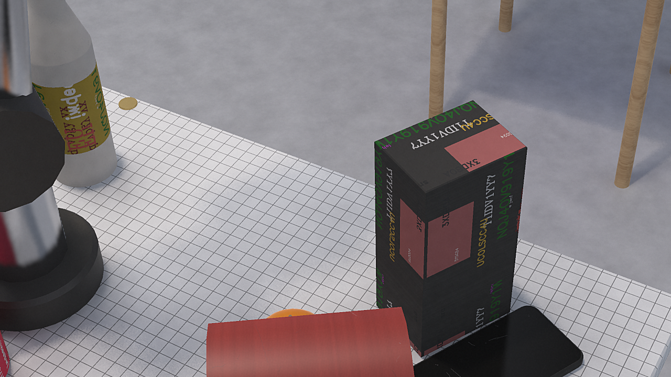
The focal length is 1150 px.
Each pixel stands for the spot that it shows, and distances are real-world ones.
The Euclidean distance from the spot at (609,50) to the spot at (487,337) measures 1684mm.
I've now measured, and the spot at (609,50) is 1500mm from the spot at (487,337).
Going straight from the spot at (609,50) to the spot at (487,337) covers 1500mm.
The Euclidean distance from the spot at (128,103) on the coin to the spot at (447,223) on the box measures 400mm.
